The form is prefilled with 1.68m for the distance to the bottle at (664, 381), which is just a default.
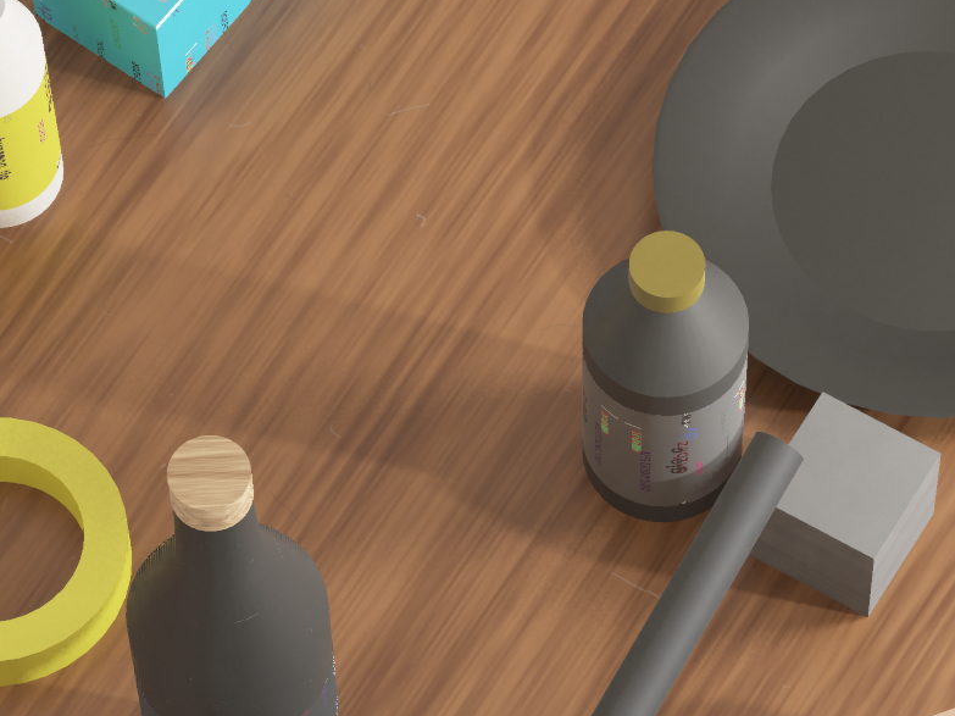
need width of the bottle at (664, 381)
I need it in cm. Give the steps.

Distance from the camera ≈ 225.7 cm
Endpoints: (582, 376), (745, 376)
Size in the image = 745 − 582 = 163 px
Focal length ≈ 5620 px
True size = distance from the camera × size in the image ÷ focal length = 225.7 × 163 ÷ 5620 = 6.5 cm
